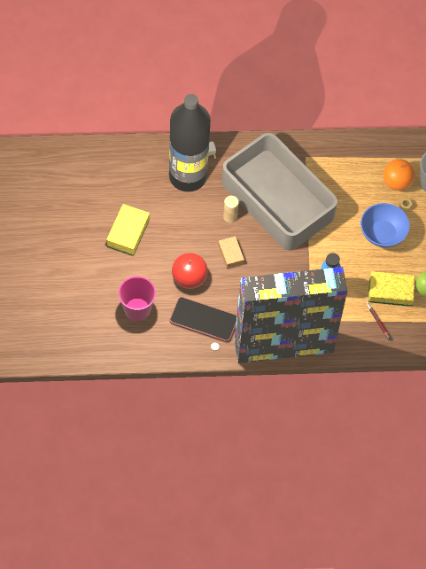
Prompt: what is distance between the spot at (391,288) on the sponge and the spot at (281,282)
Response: Close to 40 centimeters.

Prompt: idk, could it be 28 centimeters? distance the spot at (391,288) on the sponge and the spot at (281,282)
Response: It comes to 40 centimeters.

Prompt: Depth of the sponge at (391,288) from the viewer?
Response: Looks like 382 centimeters.

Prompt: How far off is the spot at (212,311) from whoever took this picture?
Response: 380 centimeters or so.

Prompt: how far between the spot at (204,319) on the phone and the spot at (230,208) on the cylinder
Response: Roughly 26 centimeters.

